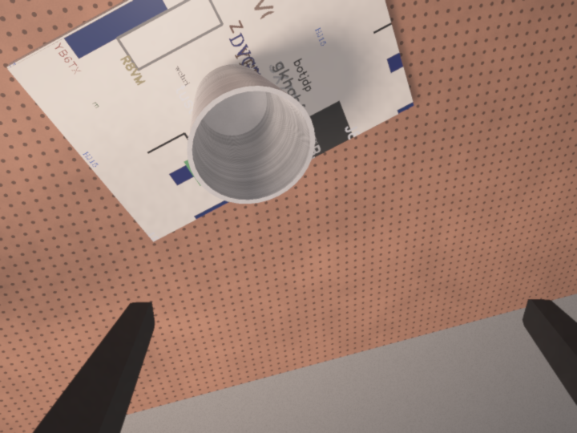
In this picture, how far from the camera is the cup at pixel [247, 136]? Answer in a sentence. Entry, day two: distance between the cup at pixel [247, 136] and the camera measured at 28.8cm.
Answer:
The depth at the cup at pixel [247, 136] is 28.8cm.
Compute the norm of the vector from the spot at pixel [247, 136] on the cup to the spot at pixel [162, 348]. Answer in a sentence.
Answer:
A string stretched from the spot at pixel [247, 136] on the cup to the spot at pixel [162, 348] would measure 19.9cm.
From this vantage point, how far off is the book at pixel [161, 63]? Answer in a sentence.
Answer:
The book at pixel [161, 63] sits 26cm from the camera.
